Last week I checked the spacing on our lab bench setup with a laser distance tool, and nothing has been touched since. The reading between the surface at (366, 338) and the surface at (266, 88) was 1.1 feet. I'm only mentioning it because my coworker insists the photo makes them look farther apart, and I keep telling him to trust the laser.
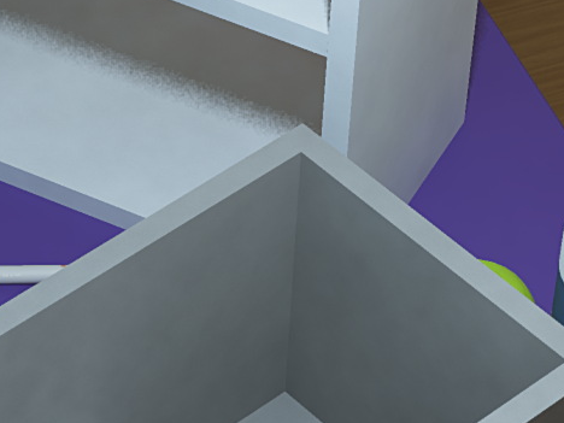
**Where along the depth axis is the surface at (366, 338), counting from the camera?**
6.8 feet

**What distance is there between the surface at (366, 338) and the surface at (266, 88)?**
1.1 feet

